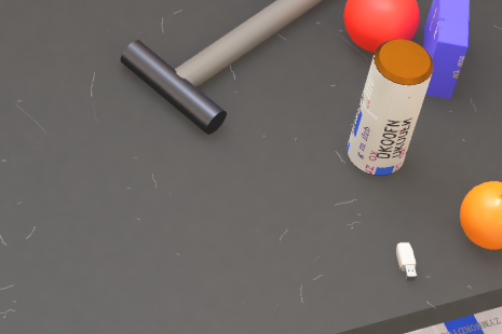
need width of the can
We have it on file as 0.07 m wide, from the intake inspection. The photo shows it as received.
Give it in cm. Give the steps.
Actual size = 7.0 cm (as stated)
No estimate is needed, so the answer is 7.0 cm.
